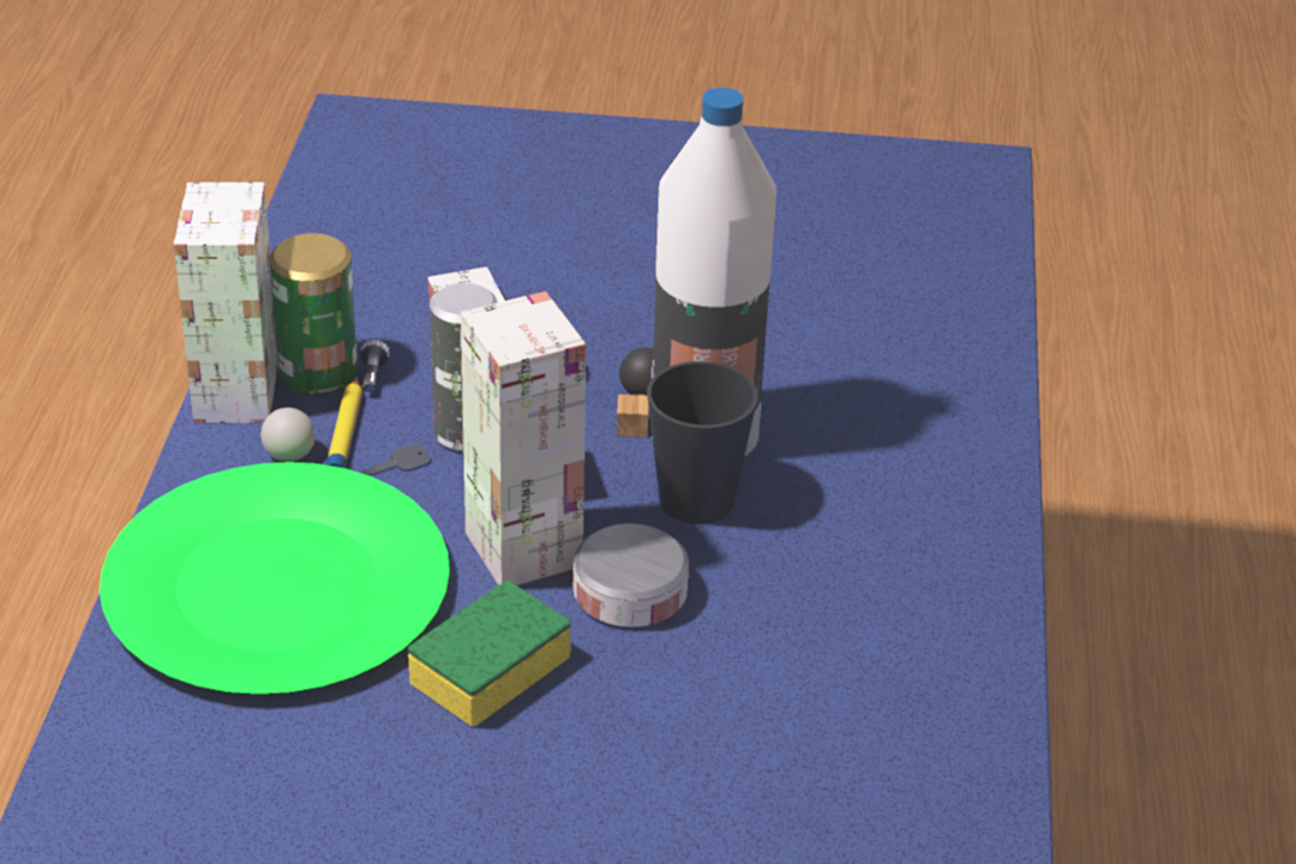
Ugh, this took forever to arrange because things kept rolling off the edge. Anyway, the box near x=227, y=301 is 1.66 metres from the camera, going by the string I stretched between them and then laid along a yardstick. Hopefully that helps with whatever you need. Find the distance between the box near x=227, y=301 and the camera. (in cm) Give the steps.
Distance: about 166.0 cm (given)
There's nothing to calculate: the depth is 166.0 cm.
